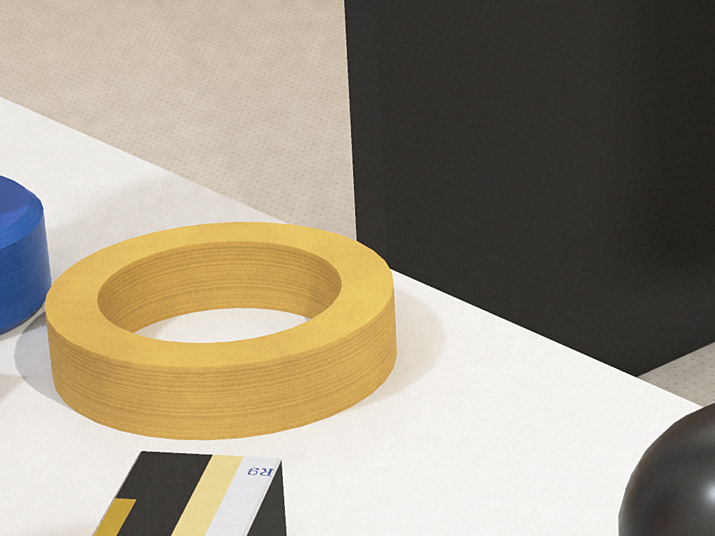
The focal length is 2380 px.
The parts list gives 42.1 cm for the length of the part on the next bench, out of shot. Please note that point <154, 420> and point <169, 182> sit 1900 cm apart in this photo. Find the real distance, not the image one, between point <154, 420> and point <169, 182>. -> It looks closer to 20.4 cm, so I'd double-check that 1900 cm.
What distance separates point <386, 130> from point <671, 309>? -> Around 51.3 cm.
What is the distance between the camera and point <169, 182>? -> Around 88.8 cm.
